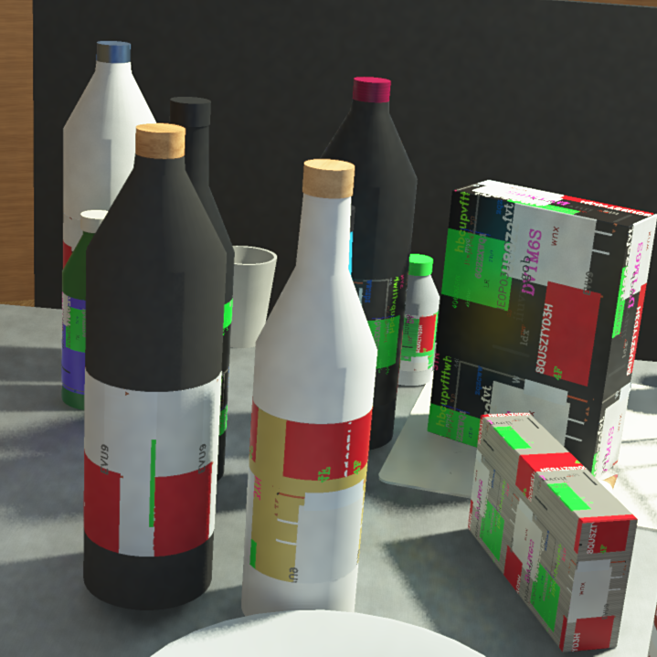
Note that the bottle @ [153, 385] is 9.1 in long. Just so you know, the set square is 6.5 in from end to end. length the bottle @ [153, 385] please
9.1 in
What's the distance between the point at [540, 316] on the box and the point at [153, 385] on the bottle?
Around 11.3 in
